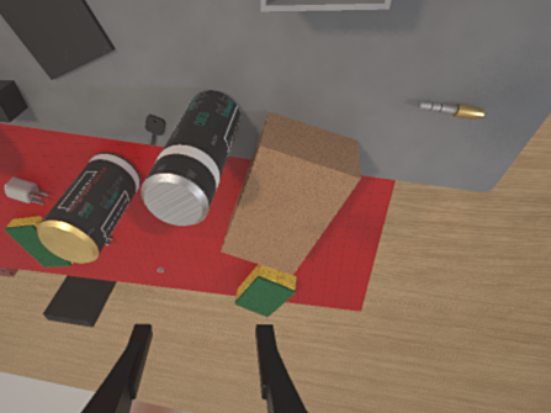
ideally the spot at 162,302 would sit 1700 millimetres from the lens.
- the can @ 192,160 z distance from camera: 250 millimetres
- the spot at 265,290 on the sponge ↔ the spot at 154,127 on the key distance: 278 millimetres
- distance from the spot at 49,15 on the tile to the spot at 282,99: 222 millimetres
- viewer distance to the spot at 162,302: 2289 millimetres
